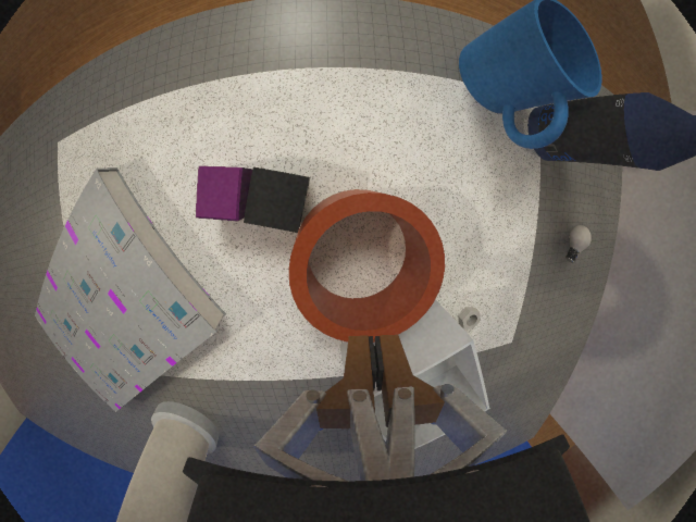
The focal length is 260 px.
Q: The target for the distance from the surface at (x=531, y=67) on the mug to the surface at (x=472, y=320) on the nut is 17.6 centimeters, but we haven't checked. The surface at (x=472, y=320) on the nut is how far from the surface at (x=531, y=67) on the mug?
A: I'd say 21.8 centimeters.
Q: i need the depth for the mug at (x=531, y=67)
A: 9.6 centimeters, roughly.
